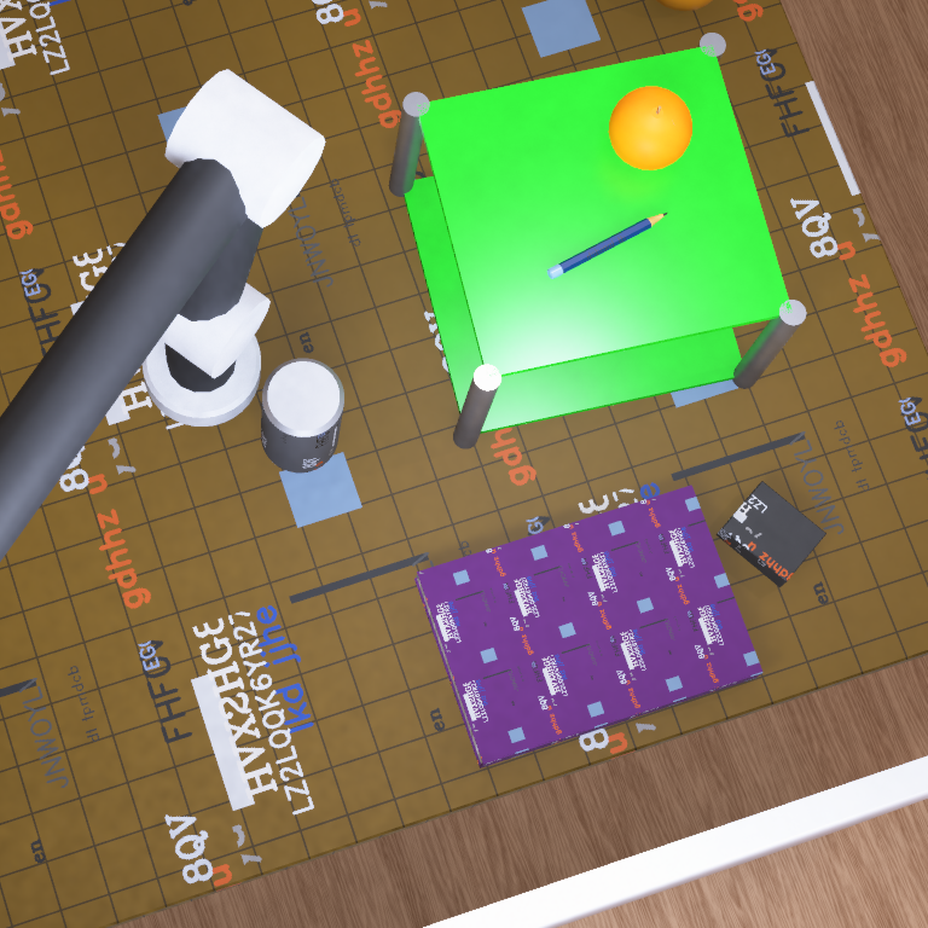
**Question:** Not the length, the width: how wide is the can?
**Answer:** 0.2 ft.

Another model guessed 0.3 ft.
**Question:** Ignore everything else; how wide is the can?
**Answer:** 0.2 ft.

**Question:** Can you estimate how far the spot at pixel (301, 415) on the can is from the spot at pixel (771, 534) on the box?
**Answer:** 1.4 ft.

